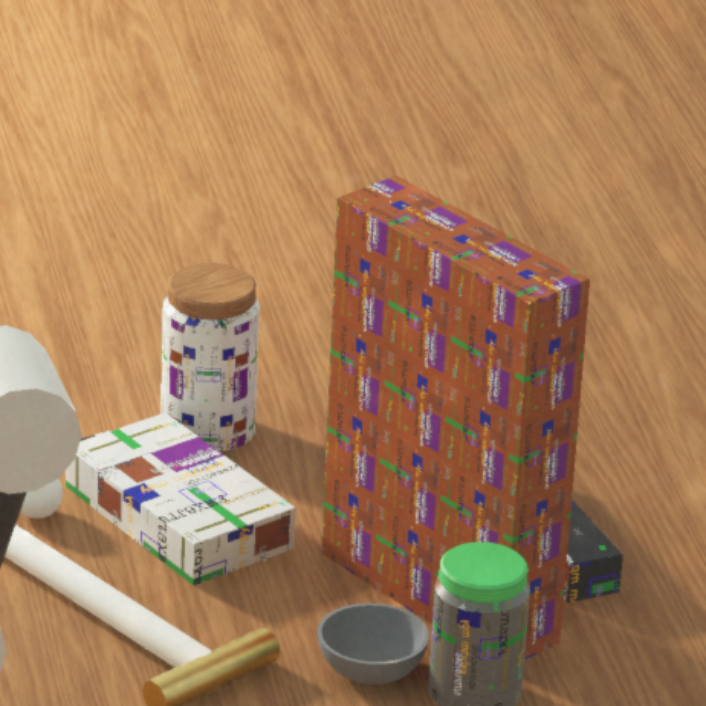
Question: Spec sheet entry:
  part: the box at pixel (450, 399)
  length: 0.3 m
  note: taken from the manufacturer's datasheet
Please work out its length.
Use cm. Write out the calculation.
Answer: Real size = 30.0 cm, as given
No estimate is needed, so the answer is 30.0 cm.
